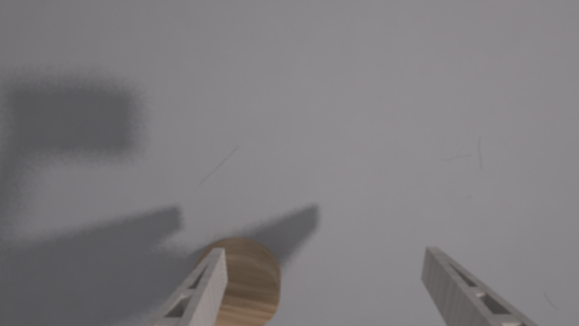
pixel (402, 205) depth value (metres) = 0.18
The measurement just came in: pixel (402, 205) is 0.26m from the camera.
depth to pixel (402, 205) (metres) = 0.26
